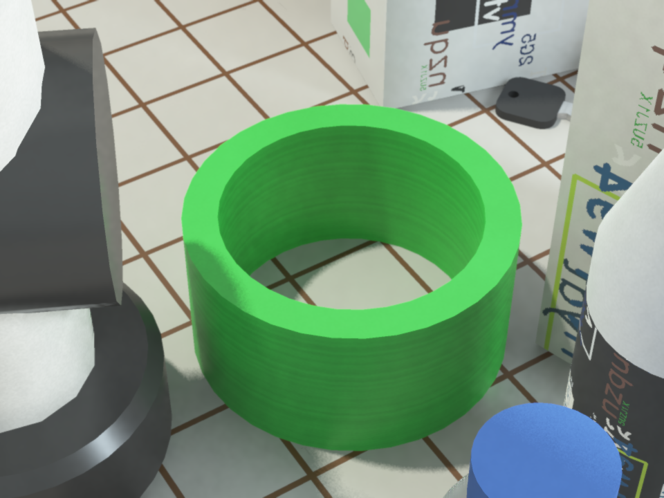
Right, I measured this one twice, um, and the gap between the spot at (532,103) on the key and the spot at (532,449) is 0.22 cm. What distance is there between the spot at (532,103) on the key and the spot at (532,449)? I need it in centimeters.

0.22 cm can't be right. It looks like about 24 cm.

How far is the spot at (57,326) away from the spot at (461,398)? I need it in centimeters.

~12 cm.

